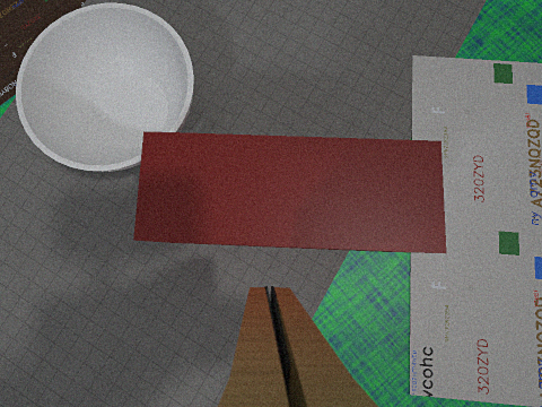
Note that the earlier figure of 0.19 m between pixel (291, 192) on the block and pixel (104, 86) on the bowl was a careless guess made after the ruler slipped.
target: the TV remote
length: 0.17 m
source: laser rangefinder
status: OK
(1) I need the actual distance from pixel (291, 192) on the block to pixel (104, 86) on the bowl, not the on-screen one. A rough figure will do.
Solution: 0.15 m
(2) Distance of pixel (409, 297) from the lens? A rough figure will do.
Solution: 0.19 m
